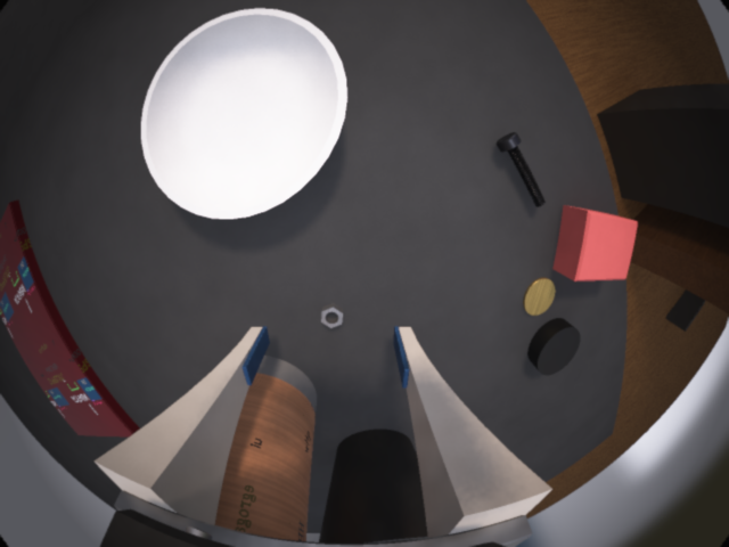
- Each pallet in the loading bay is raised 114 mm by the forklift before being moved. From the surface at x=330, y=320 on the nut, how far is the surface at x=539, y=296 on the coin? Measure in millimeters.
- 114 mm
